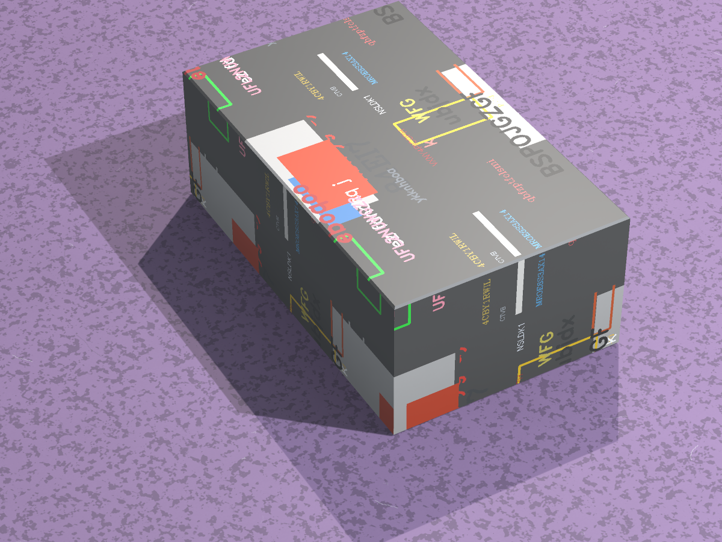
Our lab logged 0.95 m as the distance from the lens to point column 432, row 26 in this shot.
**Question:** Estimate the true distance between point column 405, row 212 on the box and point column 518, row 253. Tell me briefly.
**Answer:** 0.044 m

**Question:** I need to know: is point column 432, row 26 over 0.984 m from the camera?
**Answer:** No.

